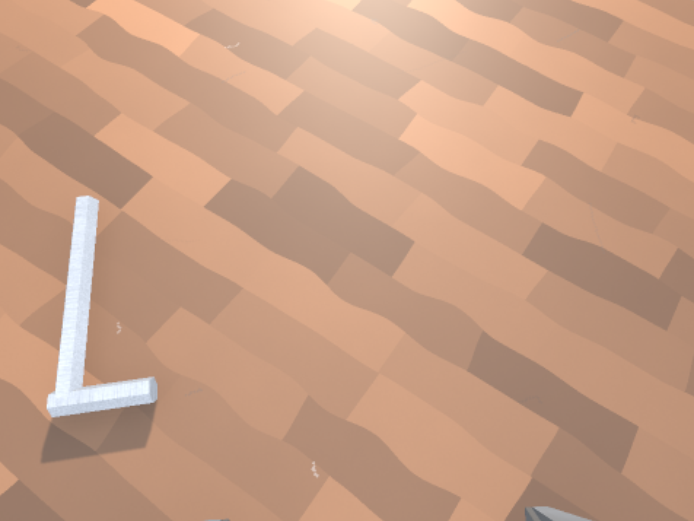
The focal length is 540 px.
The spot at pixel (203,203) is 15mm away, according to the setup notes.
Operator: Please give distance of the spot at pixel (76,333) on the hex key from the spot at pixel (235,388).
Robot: My estimate is 52mm.
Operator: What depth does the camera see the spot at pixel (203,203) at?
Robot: I think there's been a mix-up: it looks like 203mm, not 15mm.
